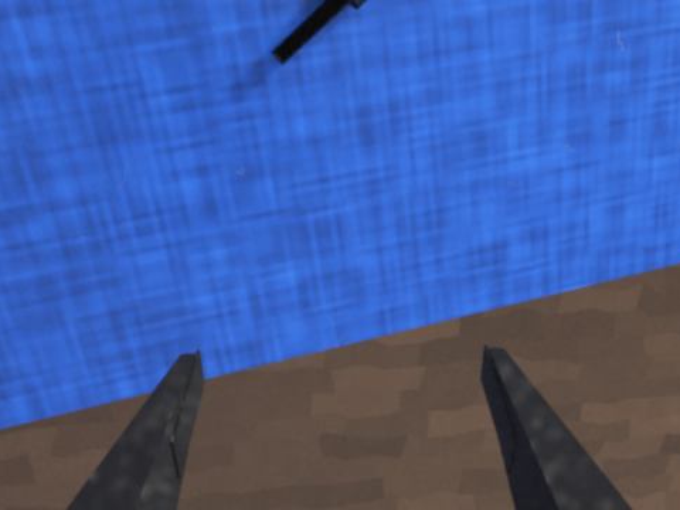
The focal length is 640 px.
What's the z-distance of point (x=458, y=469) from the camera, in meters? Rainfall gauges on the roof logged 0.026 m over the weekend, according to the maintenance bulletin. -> 1.242
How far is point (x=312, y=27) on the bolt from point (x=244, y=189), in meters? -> 0.075
